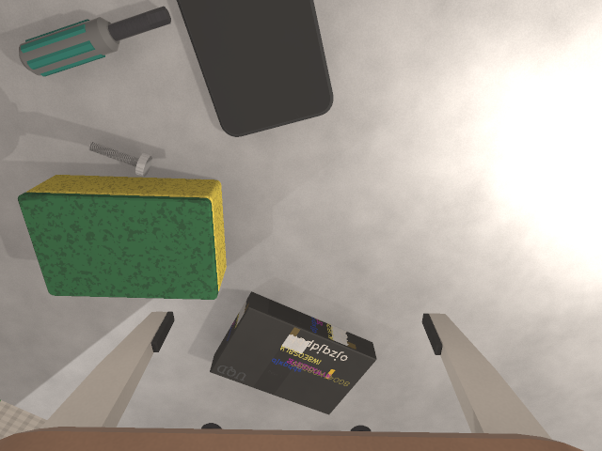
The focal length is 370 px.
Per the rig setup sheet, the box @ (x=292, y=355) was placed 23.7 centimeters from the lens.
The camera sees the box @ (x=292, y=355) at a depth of 23.7 centimeters.
